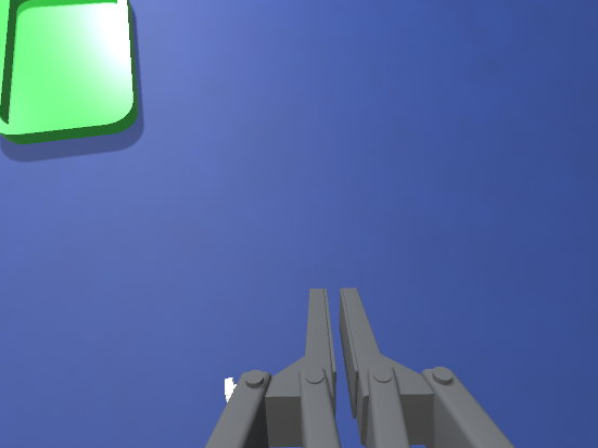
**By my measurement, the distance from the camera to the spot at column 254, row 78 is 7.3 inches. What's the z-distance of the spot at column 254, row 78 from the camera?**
7.3 inches

